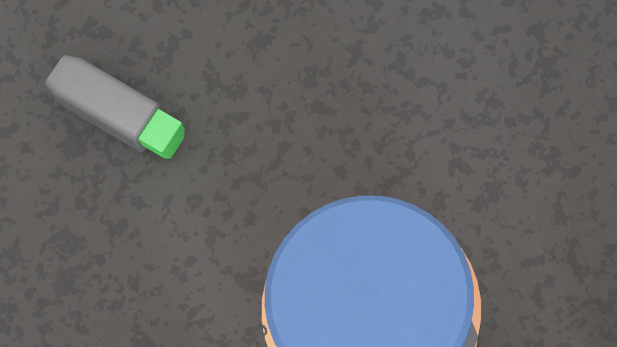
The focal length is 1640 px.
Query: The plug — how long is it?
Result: 5.1 cm
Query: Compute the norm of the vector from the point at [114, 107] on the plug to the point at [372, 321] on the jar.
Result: 16.3 cm
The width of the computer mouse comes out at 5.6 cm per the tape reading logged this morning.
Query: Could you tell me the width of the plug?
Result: 1.8 cm
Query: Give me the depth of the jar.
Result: 46.2 cm
